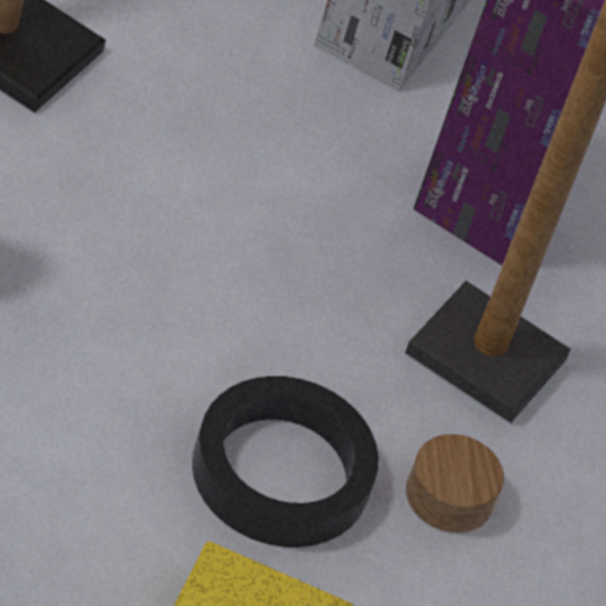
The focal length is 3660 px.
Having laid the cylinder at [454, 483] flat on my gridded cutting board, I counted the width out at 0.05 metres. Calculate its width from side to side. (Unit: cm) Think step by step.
True span = 5.0 cm, as given
No estimate is needed, so the answer is 5.0 cm.
